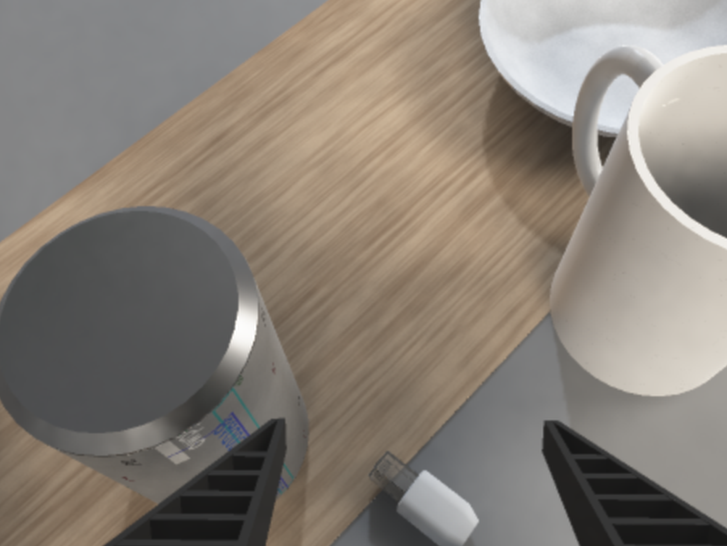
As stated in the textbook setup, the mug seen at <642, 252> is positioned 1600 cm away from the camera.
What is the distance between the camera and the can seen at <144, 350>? It's 16 cm away.
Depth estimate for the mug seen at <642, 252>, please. About 20 cm, going by the photo. Is 1600 cm a typo?
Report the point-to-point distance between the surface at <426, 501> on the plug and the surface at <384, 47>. The distance is about 23 cm.
